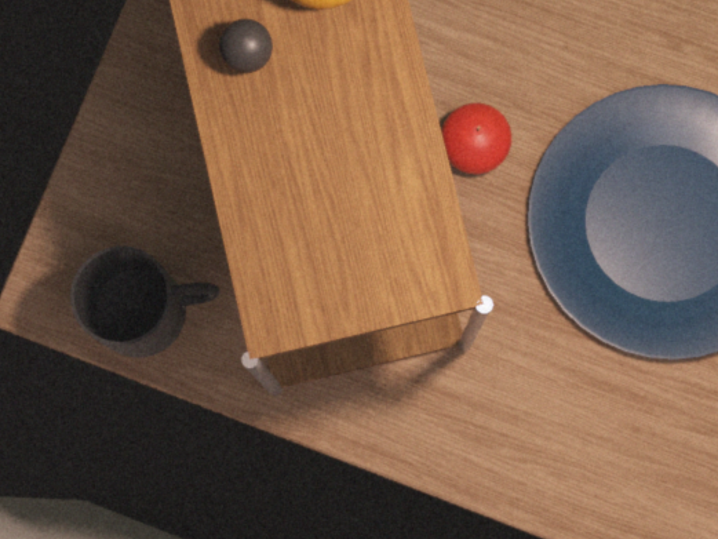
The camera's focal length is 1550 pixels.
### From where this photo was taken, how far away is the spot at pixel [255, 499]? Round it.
Around 220 centimetres

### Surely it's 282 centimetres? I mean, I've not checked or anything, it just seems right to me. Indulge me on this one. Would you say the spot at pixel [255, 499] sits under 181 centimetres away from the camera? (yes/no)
No

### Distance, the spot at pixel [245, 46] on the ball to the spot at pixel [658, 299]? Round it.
Around 48 centimetres

